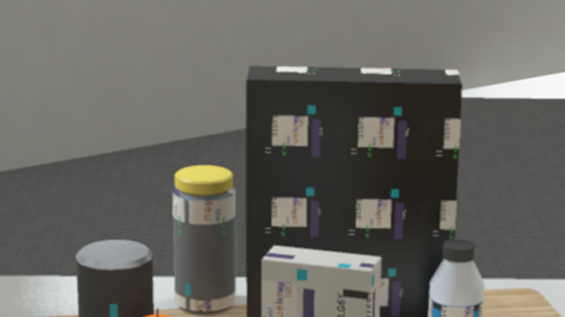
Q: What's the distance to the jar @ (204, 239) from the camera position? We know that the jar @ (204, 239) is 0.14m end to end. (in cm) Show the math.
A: True size ≈ 14.0 cm (as stated)
Opposite edges: (203, 165), (203, 313)
Size in the image = 313 - 165 = 148 px
Focal length ≈ 1490 px
Distance = focal length × true size / size in the image = 1490 × 14.0 / 148 = 140.9 cm
